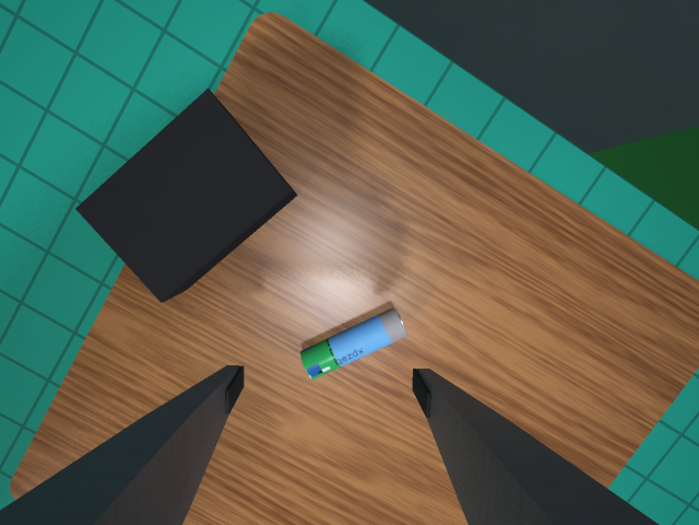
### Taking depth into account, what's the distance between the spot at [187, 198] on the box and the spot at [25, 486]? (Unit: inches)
10.1

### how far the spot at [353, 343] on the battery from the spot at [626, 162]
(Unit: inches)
51.8

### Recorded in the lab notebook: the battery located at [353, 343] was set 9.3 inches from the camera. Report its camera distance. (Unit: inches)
9.3

